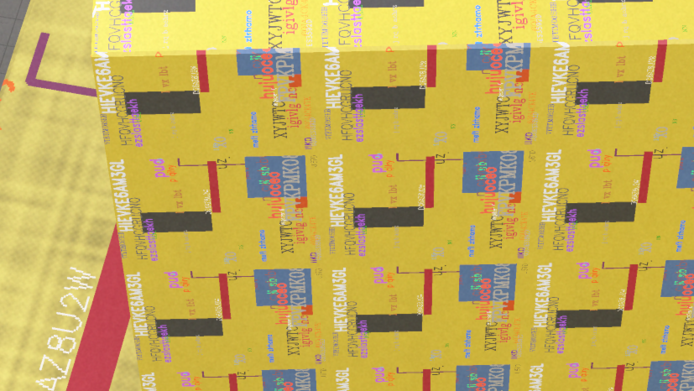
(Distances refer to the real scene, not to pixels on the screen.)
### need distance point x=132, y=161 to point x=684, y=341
6.8 in

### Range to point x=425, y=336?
31.8 in

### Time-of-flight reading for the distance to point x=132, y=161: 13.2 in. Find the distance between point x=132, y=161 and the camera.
13.2 in

